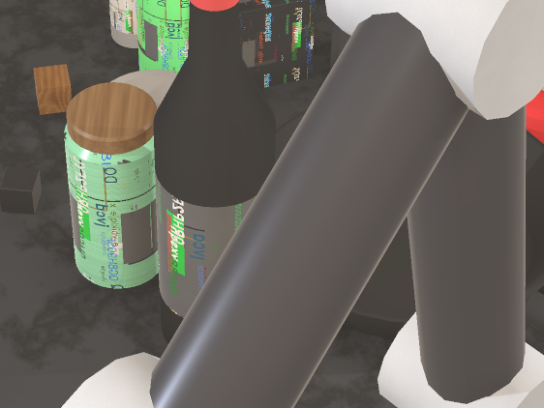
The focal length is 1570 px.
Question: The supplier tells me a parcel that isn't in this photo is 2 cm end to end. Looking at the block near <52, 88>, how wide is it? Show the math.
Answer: Depth ≈ 124.1 cm
Edges: (35, 91), (70, 87)
Span in pixels = √((70 − 35)² + (91 − 87)²) = 35 px
Actual span = depth × span in pixels ÷ focal length = 124.1 × 35 ÷ 1570 = 2.8 cm
